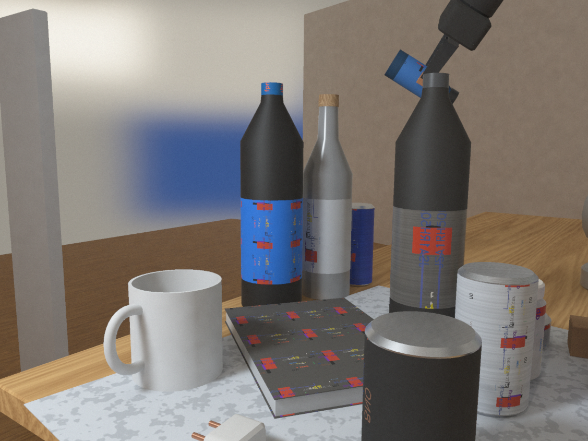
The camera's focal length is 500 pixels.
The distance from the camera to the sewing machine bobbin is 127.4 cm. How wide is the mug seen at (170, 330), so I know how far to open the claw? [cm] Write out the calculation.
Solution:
Depth ~ 46.1 cm
Opposite edges: (105, 331), (221, 329)
Apparent span = sqrt((221 - 105)**2 + (331 - 329)**2) = 116 px
Actual span = depth * apparent span / focal length = 46.1 * 116 / 500 = 10.7 cm
